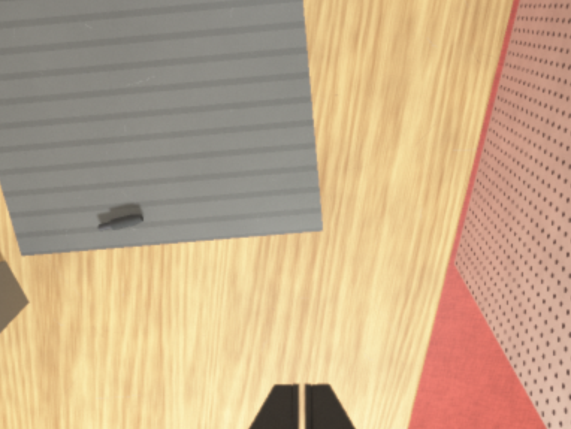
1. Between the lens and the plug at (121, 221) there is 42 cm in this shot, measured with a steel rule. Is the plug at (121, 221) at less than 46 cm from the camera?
yes
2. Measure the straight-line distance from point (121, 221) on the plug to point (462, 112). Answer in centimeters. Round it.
roughly 26 cm
